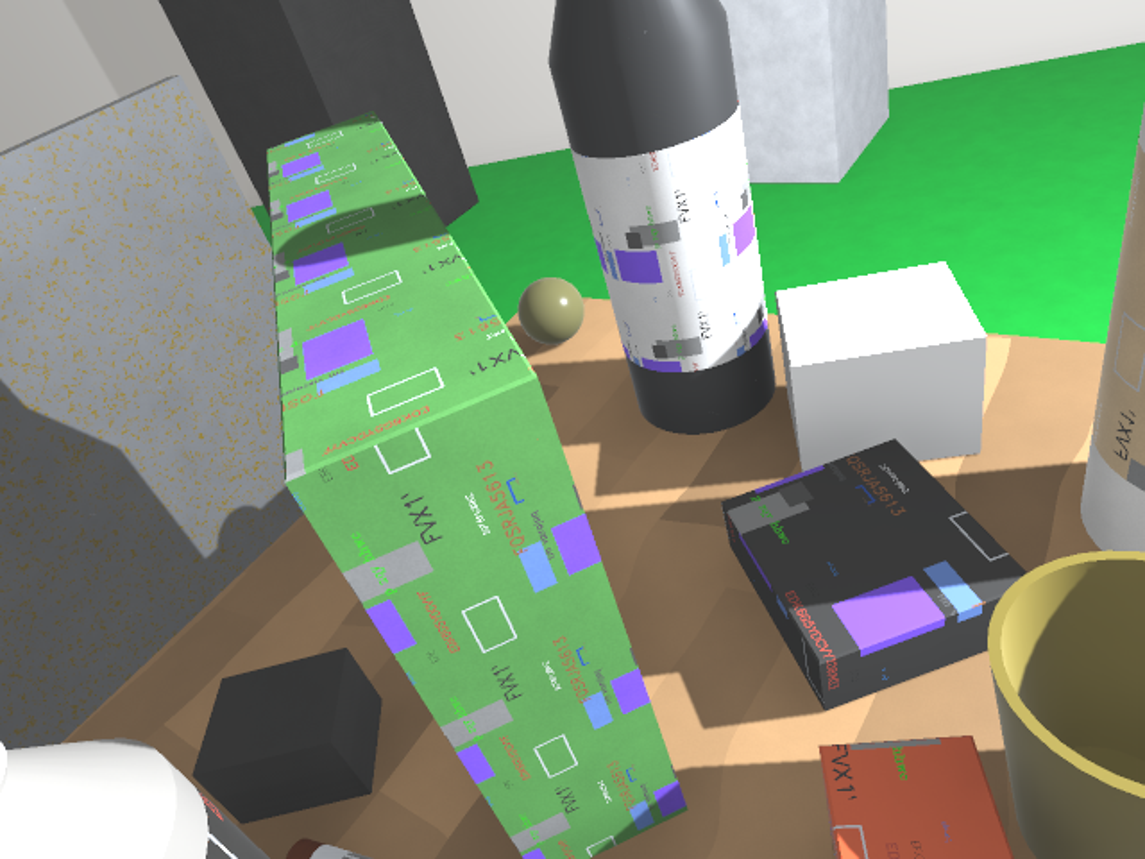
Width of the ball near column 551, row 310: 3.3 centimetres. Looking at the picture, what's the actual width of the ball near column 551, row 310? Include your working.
Actual size ≈ 3.3 cm, as given
There's nothing to calculate: the width is 3.3 cm.
